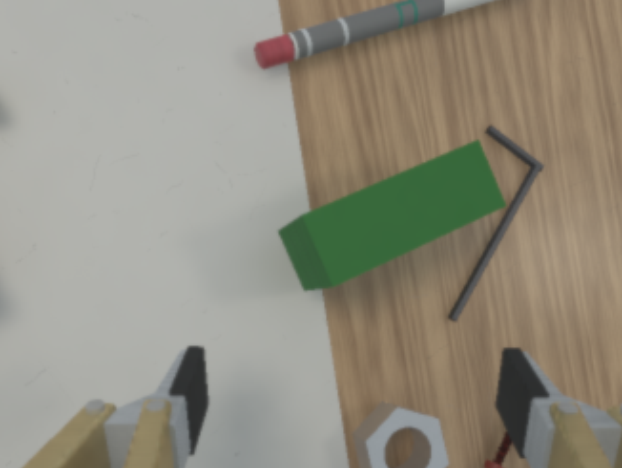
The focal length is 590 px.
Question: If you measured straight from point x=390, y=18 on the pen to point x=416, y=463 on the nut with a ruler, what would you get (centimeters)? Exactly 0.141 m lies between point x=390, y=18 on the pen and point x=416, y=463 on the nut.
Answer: 14.1 cm

